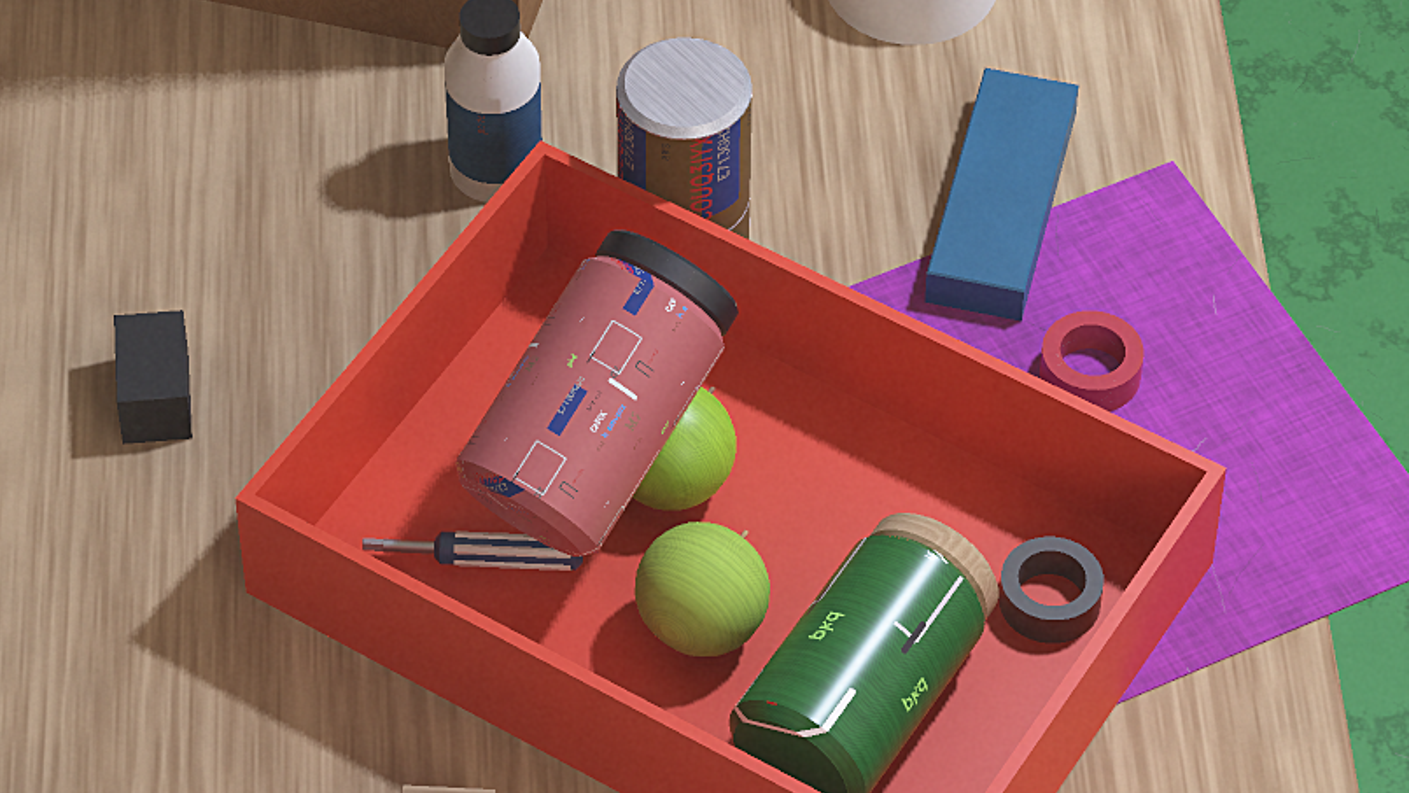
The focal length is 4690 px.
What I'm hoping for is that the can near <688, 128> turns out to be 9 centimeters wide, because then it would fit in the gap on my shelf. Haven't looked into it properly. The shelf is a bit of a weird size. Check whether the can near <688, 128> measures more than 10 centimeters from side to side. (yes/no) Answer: No
